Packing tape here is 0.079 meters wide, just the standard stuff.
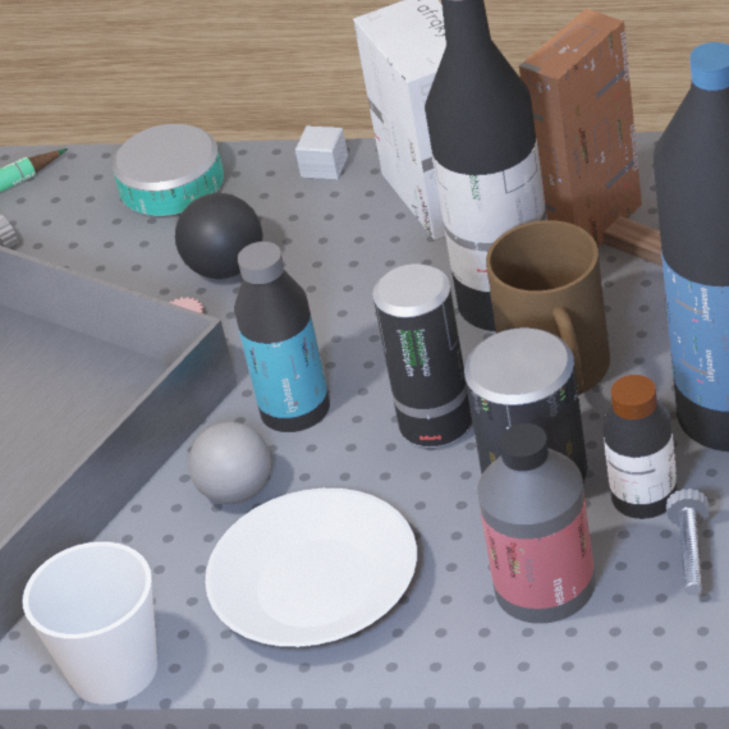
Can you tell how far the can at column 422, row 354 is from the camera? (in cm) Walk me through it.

Real span ≈ 5.1 cm
Edge pixels: (387, 362), (460, 348)
Span in the image = √((460 - 387)² + (362 - 348)²) = 74 px
Focal length ≈ 2420 px
Depth = focal length × real span / span in the image = 2420 × 5.1 / 74 = 166.8 cm
